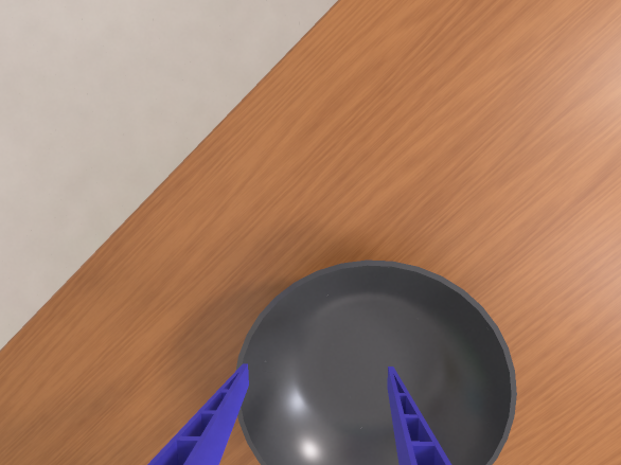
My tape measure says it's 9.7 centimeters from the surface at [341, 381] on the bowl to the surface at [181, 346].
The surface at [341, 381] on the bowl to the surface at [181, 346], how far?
Using the given value, 9.7 centimeters.
